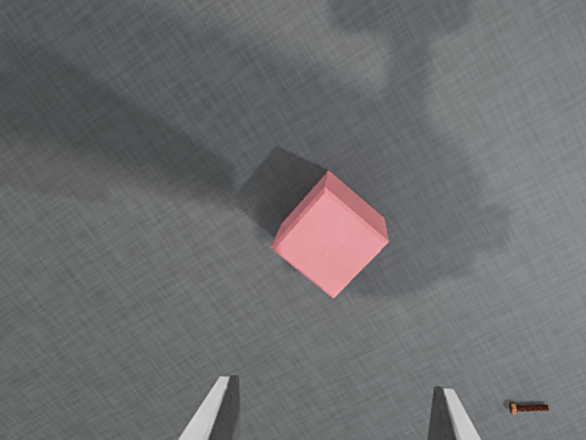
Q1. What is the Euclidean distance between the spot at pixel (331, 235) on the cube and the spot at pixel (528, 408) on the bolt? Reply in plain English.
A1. It's about 5.2 inches.

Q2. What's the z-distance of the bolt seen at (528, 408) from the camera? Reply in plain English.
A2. Roughly 8.4 inches from the viewpoint.

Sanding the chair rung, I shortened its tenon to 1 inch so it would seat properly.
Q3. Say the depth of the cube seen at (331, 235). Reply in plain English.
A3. 6.7 inches from the camera.

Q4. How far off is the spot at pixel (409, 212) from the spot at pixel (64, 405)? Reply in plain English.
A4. Straight line: 7.7 inches.

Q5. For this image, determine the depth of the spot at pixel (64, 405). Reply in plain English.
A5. The camera is 9.7 inches from the spot at pixel (64, 405).

